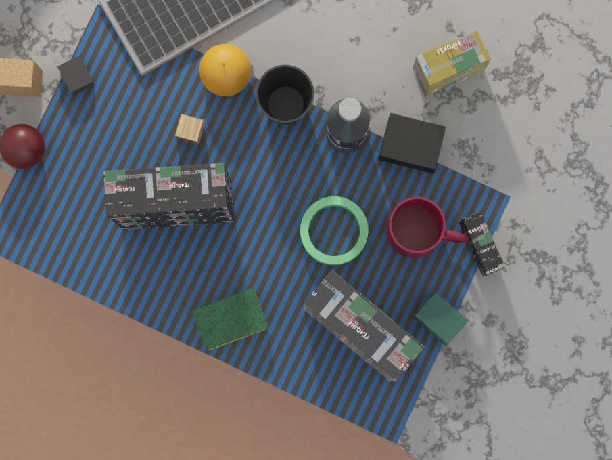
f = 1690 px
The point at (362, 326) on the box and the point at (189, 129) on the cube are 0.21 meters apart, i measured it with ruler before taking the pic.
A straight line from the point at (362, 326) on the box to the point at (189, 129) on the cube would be 0.21 meters long.
